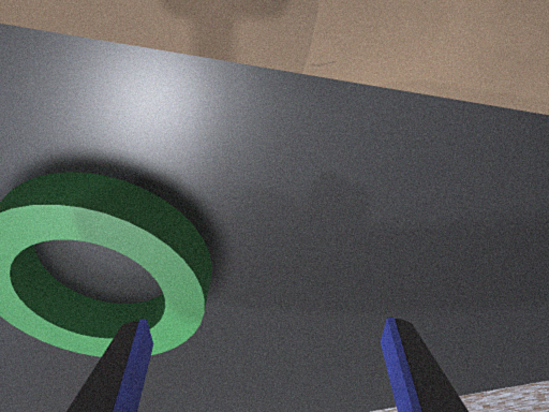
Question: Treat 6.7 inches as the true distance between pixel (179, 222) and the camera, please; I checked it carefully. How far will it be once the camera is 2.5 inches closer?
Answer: 4.2 inches

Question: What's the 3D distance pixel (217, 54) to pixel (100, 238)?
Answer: about 3.2 inches

